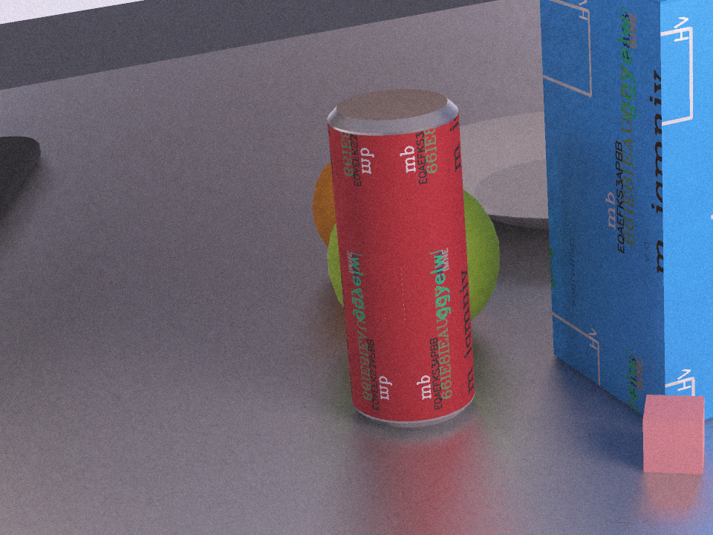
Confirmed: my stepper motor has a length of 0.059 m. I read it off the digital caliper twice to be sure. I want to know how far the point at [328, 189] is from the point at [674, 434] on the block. 0.268 m
